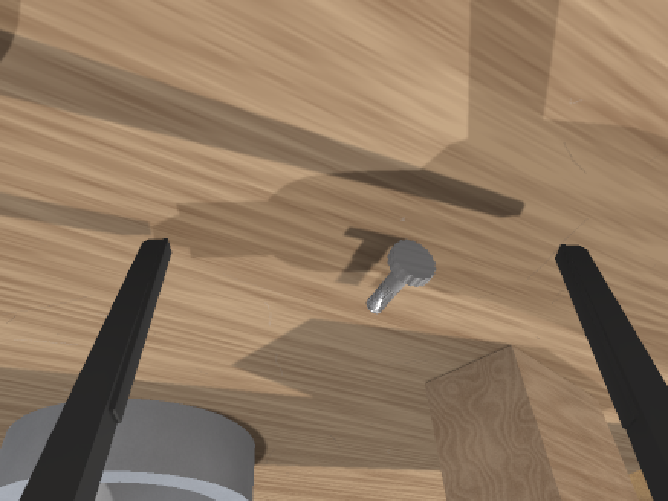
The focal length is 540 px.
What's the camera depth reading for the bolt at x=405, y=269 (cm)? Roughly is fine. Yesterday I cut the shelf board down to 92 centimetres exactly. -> It's 13 centimetres away.
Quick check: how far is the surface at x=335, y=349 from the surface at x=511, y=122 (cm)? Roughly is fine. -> Approximately 10 centimetres.
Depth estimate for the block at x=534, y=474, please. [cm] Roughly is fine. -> Roughly 16 centimetres from the viewpoint.
